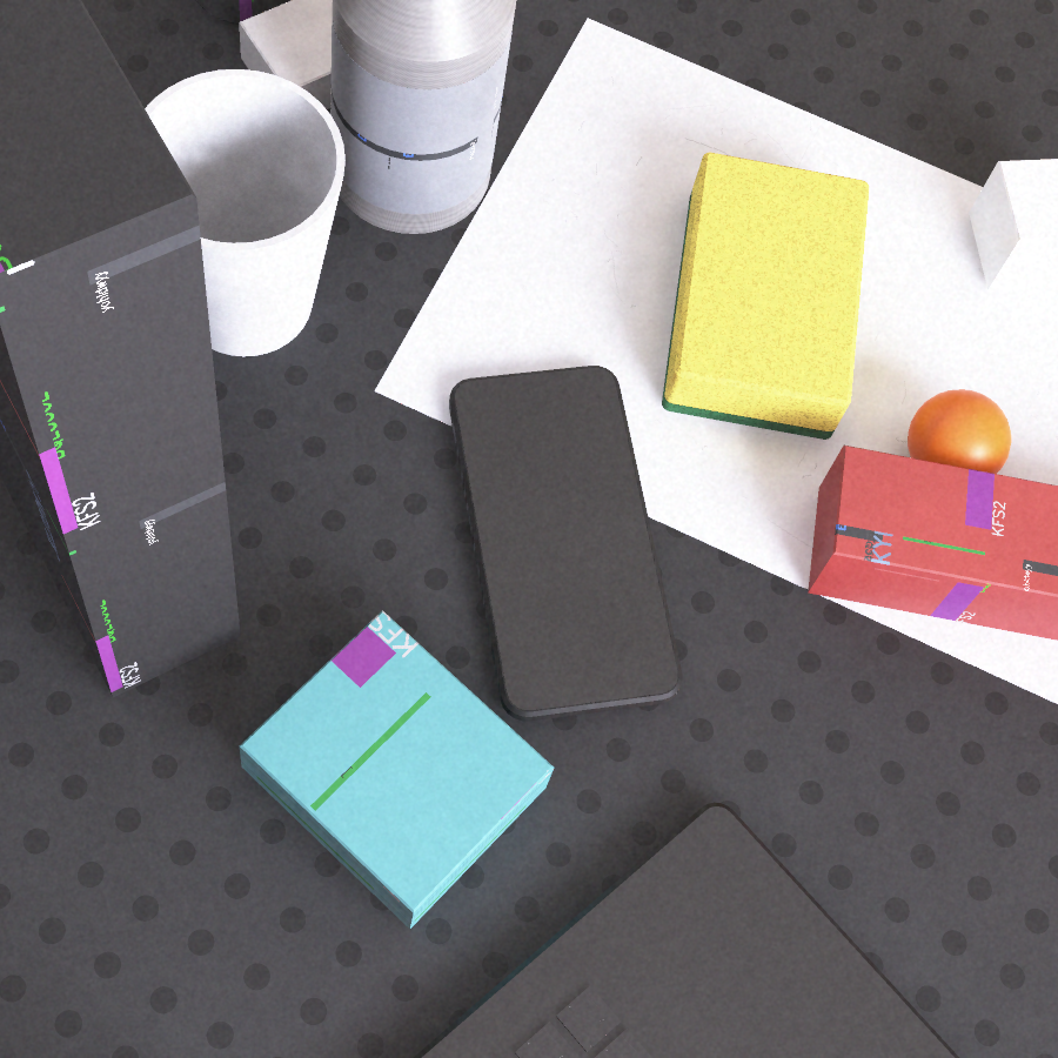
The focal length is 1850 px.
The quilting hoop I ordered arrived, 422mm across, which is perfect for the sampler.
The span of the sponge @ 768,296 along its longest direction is 112mm.
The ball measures 38mm across.
